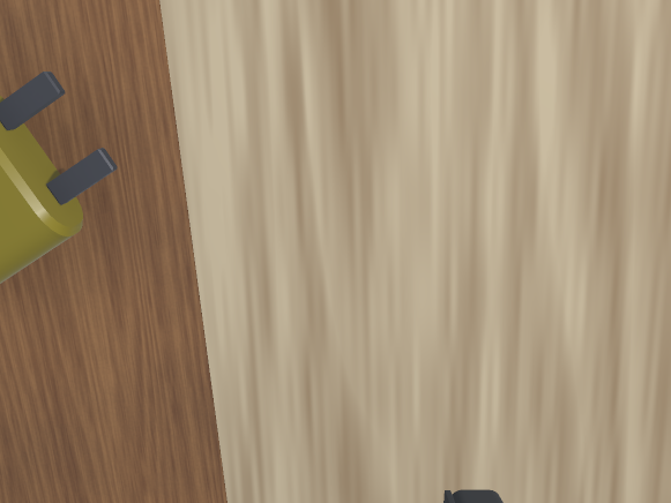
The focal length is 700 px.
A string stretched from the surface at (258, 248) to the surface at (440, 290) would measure 5 centimetres.
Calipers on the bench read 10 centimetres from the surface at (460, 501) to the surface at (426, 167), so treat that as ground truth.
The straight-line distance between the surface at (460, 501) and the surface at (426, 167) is 10 centimetres.
